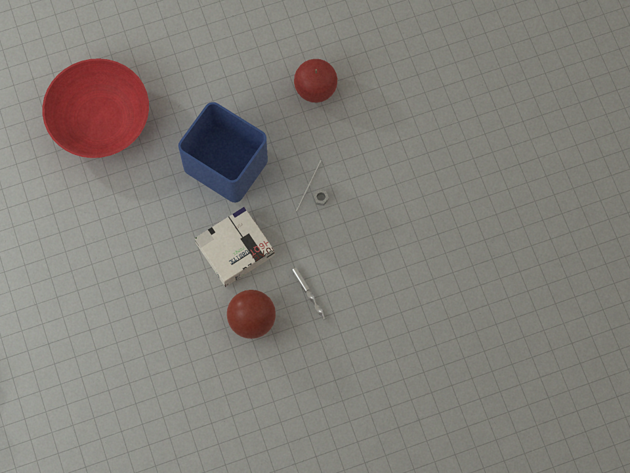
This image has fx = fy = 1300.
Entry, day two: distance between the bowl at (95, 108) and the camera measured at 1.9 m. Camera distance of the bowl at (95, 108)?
1.9 m

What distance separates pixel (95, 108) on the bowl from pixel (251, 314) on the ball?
approximately 0.4 m

